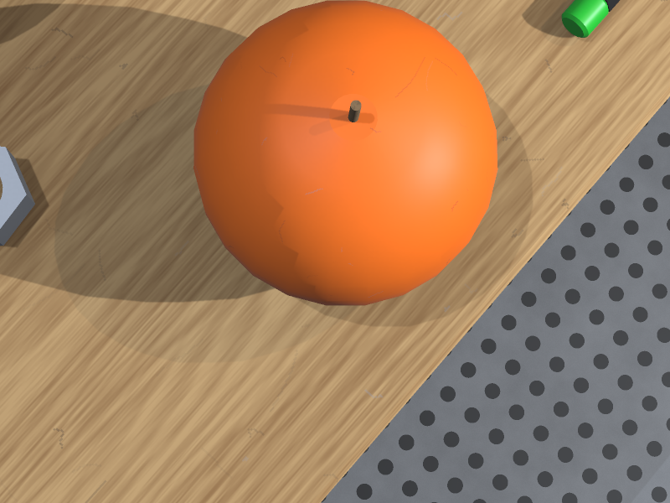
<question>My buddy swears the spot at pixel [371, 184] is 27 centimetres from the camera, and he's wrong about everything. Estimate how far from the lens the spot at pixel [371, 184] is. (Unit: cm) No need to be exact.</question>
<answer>31</answer>
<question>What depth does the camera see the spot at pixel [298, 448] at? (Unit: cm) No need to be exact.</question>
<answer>37</answer>
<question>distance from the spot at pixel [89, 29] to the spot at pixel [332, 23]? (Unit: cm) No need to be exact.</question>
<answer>10</answer>
